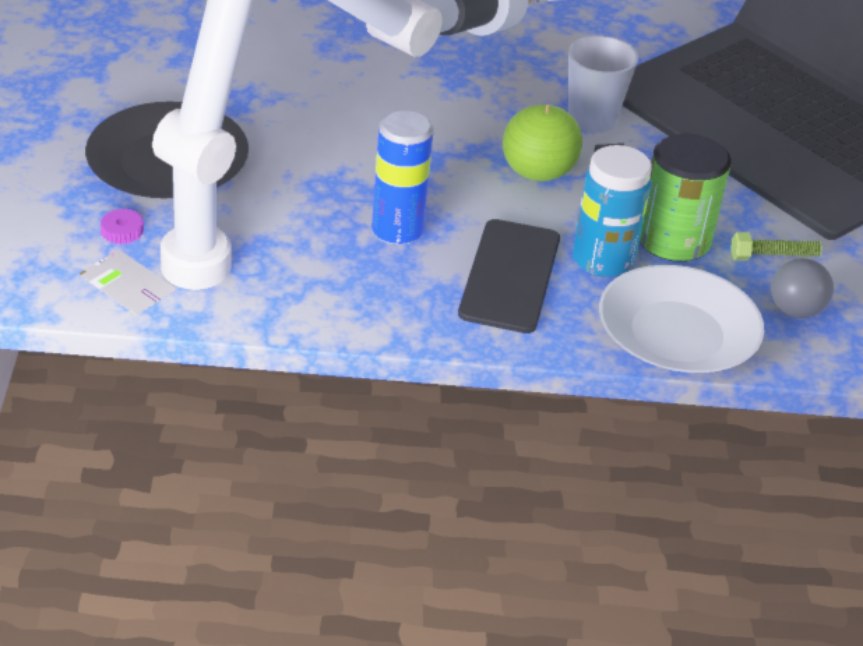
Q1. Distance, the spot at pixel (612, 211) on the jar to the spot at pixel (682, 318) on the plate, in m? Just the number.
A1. 0.12

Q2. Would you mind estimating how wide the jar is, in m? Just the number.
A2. 0.06

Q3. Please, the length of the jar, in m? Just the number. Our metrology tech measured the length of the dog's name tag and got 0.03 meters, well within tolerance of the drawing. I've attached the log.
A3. 0.13

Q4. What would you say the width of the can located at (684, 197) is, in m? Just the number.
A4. 0.07

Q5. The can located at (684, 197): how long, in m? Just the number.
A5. 0.13

